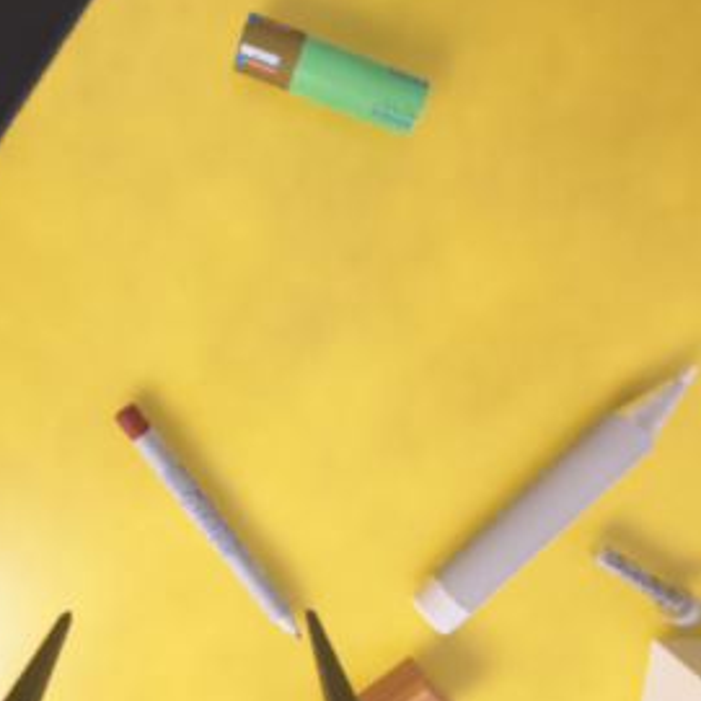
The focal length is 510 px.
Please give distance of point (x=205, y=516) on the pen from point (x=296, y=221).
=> about 12 cm
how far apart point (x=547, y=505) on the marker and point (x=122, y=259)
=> about 18.7 cm
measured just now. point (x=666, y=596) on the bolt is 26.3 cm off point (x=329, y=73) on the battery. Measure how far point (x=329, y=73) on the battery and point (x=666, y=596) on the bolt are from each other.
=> 26.3 cm
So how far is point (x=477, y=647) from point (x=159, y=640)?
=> about 15.2 cm
